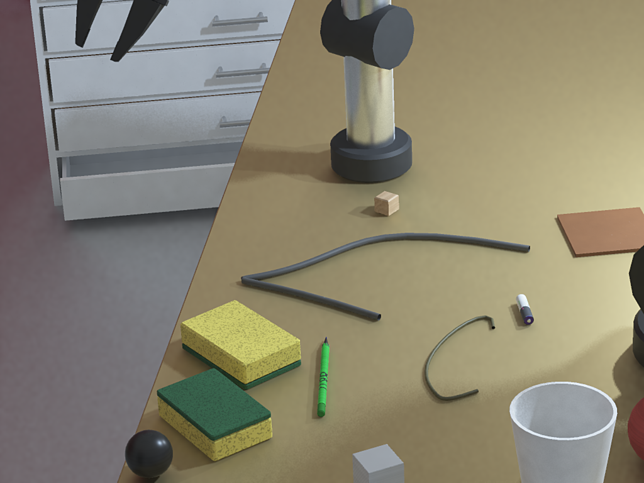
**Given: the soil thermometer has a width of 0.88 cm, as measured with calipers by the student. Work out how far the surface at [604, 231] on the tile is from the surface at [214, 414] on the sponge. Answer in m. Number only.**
0.54

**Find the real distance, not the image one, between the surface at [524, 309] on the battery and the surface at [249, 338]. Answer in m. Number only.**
0.28

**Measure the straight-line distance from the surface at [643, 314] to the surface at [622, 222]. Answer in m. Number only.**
0.29

